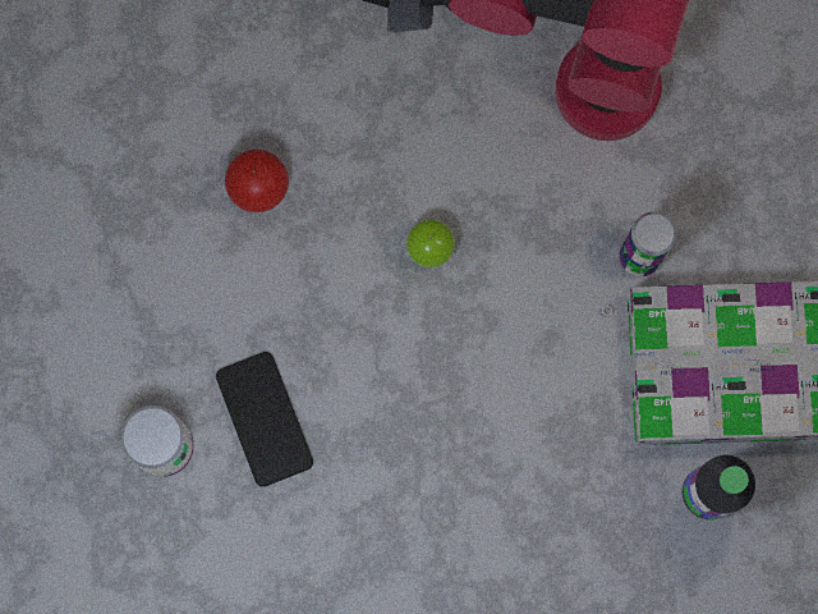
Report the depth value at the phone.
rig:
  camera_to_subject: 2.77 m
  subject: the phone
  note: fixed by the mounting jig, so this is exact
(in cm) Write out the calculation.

Distance from the camera = 277.0 cm, as given
Answer: 277.0 cm
